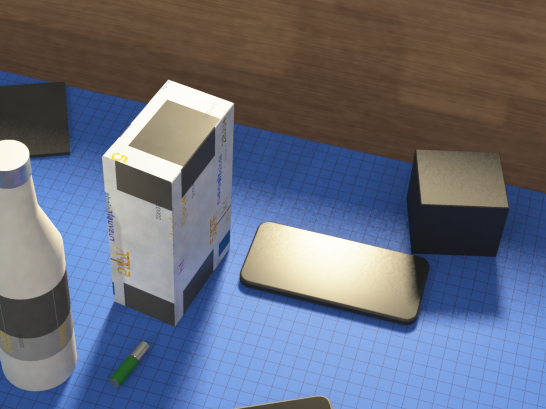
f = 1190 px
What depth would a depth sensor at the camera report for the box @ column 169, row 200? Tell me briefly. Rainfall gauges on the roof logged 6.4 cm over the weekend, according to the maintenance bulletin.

88.6 cm or so.

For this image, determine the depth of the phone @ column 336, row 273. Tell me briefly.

Maybe 103.3 cm.

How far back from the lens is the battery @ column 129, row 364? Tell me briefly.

Roughly 95.5 cm from the viewpoint.

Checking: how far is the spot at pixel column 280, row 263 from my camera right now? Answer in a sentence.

The spot at pixel column 280, row 263 sits about 103.8 cm away.

